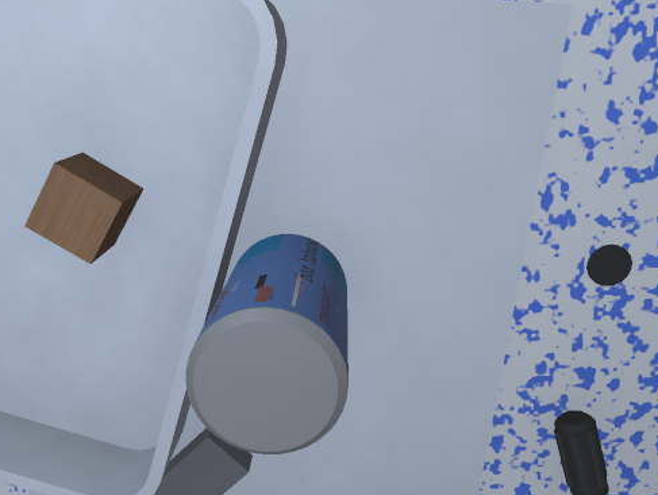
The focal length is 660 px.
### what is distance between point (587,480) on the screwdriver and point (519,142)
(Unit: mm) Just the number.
198

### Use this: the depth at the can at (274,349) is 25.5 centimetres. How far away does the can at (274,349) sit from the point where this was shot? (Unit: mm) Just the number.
255

